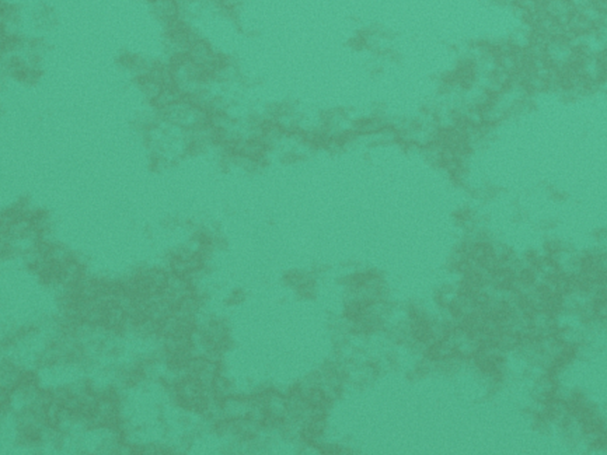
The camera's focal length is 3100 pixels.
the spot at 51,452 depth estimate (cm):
113.6
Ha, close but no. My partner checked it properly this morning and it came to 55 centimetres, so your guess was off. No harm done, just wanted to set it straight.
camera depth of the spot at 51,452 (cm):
55
